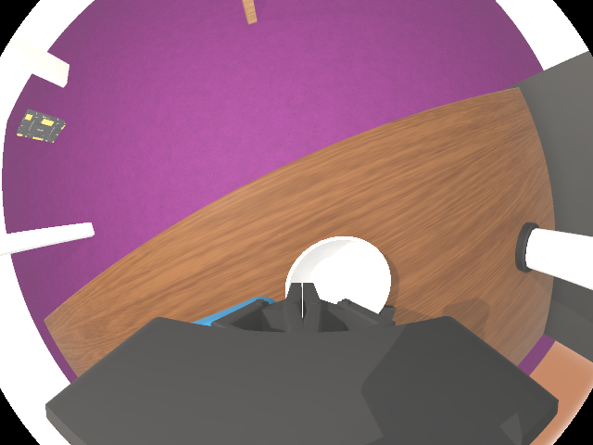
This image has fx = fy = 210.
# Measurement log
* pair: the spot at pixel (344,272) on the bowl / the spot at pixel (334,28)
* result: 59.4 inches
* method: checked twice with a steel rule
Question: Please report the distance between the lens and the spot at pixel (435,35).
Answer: The spot at pixel (435,35) has a depth from the camera of 37 inches.

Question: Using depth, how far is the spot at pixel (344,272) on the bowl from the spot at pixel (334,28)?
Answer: The 3D distance between the spot at pixel (344,272) on the bowl and the spot at pixel (334,28) comes to 59.4 inches.

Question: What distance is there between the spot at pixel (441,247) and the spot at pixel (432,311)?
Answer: The segment joining the spot at pixel (441,247) and the spot at pixel (432,311) has a length of 3.5 inches.

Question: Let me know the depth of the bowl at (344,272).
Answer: Relative to the camera, the bowl at (344,272) sits at a depth of 8.2 inches.

